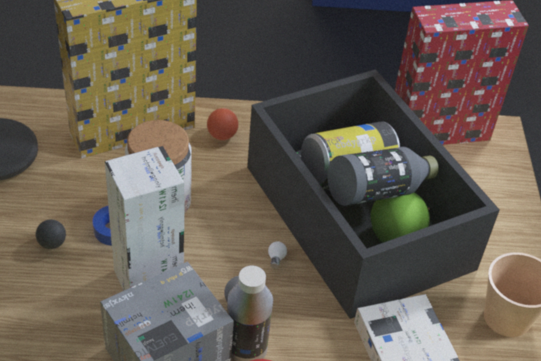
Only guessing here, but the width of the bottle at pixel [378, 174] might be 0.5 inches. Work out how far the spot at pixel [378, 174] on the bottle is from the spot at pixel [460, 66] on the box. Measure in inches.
10.1
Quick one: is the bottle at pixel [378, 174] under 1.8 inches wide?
nope
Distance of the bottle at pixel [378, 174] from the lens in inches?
45.6
